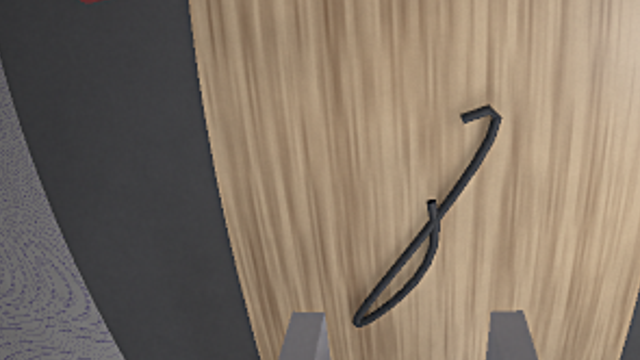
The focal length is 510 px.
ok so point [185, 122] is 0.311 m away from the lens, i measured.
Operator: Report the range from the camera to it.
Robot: 0.311 m
